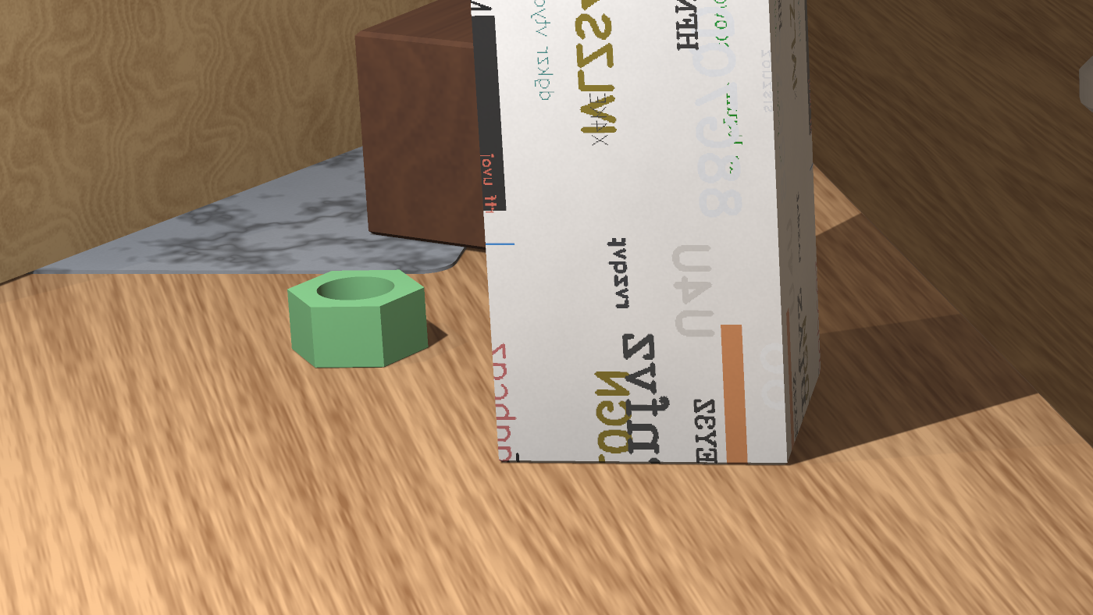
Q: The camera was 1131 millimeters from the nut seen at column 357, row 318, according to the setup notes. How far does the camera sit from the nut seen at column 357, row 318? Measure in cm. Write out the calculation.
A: Distance ≈ 113.1 cm (your figure)
No estimate is needed, so the answer is 113.1 cm.
